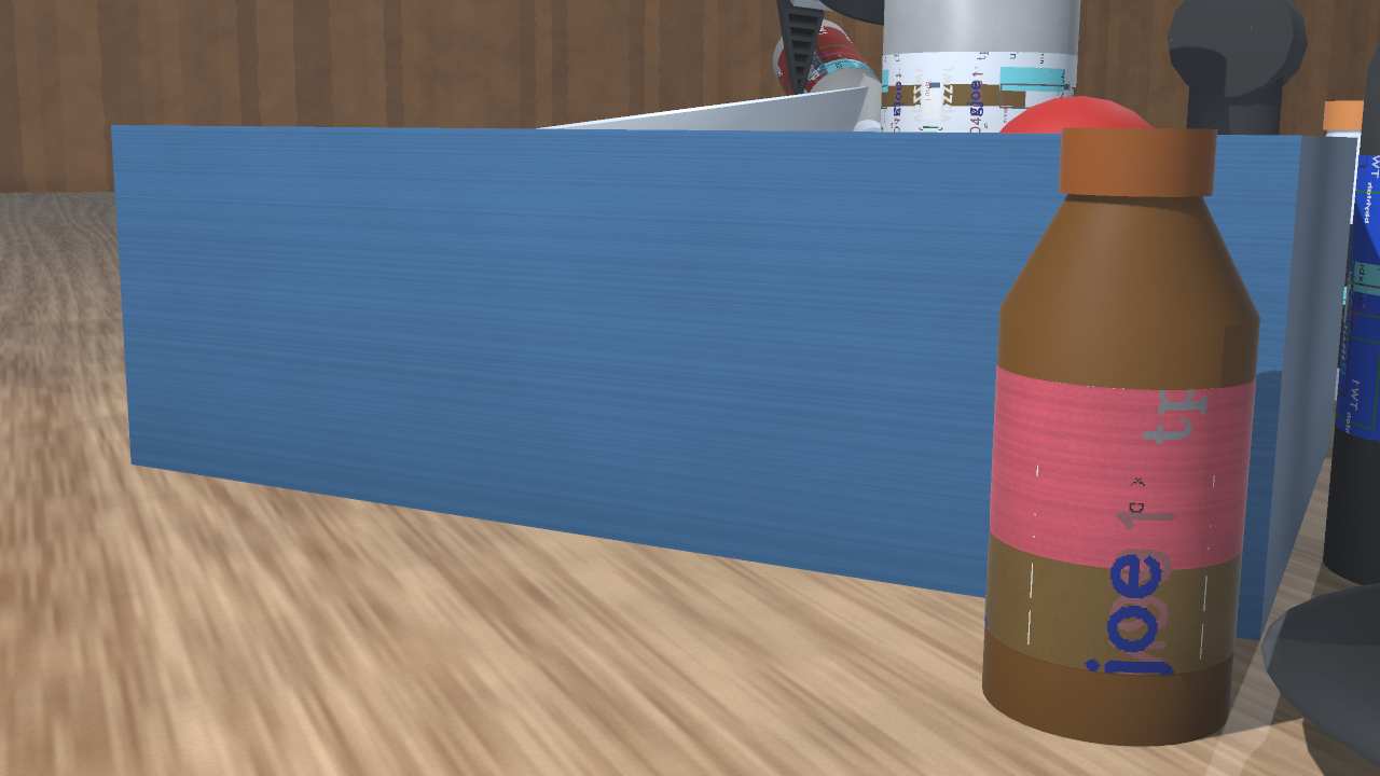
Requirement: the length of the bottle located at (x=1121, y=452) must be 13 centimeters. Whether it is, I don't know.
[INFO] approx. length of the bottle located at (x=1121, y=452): 12.1 centimeters.
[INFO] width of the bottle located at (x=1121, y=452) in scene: 5 centimeters.
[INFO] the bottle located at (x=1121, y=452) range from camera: 27.6 centimeters.
